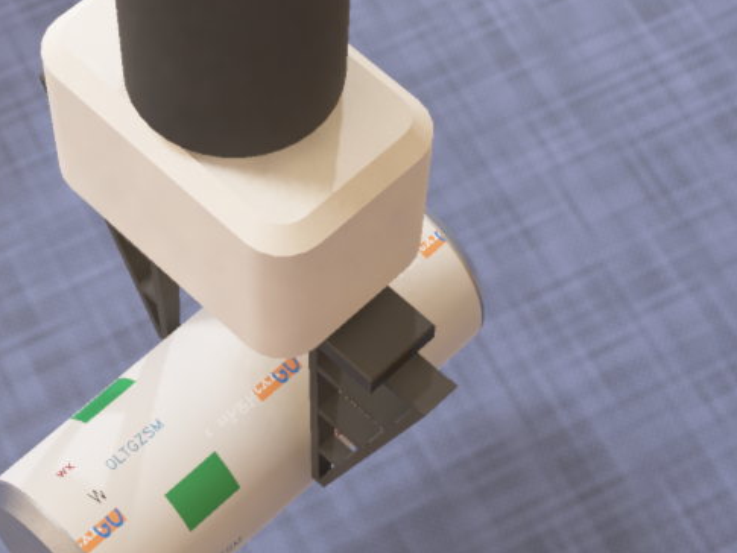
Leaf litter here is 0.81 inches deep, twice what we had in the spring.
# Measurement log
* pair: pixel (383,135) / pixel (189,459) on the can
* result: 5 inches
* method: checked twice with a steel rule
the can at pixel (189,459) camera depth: 19.3 inches
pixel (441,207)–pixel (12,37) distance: 6.3 inches
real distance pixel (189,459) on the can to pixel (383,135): 5 inches
